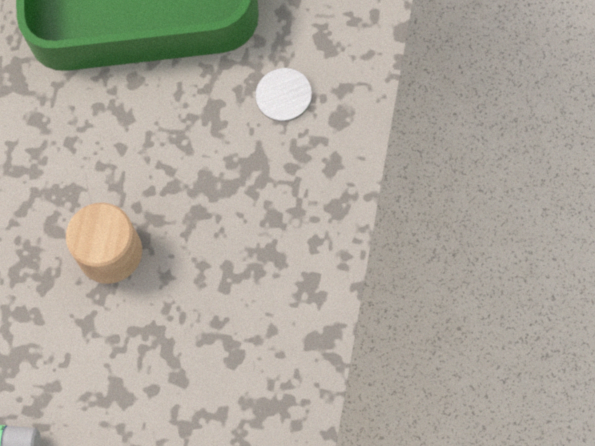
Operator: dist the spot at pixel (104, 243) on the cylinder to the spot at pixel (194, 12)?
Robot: about 11.9 centimetres
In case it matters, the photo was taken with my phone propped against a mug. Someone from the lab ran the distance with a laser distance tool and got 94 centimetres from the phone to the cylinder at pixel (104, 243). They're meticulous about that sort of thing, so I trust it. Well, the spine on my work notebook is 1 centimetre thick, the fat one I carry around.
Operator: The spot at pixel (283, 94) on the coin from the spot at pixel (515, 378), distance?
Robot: about 77.6 centimetres
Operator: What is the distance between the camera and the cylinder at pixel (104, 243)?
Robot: 94 centimetres
